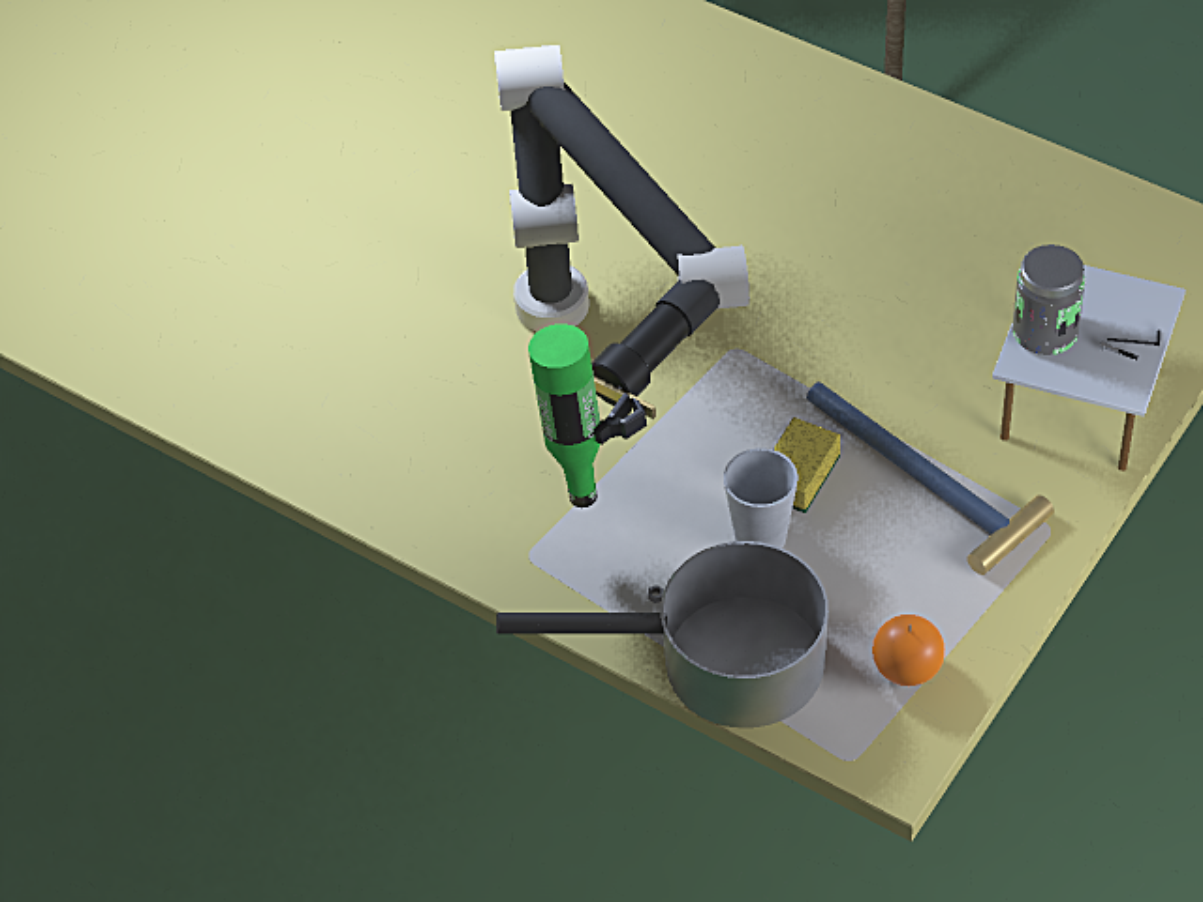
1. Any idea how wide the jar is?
roughly 0.2 feet
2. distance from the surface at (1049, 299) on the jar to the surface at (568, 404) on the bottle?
The distance is about 1.7 feet.
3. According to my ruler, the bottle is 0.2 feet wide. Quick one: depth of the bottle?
The depth is 9.7 feet.
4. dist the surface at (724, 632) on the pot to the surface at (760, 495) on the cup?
0.6 feet
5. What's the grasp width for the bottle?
0.2 feet wide.
